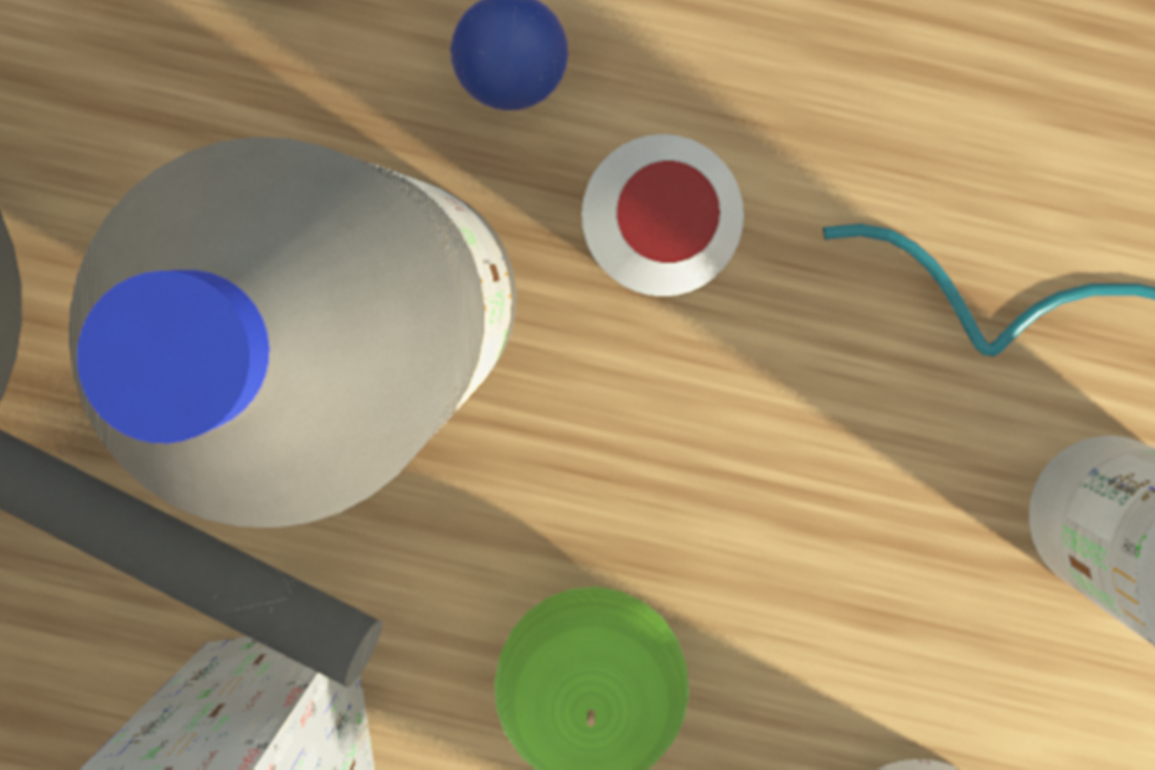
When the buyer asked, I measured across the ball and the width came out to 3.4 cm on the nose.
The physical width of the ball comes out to 3.4 cm.
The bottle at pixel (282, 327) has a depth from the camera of 23.7 cm.
